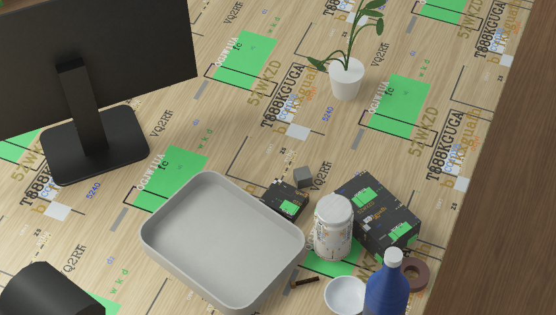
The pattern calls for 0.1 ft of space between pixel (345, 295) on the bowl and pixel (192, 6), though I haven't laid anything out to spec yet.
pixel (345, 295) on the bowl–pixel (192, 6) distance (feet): 3
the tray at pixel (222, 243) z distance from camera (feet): 5.8
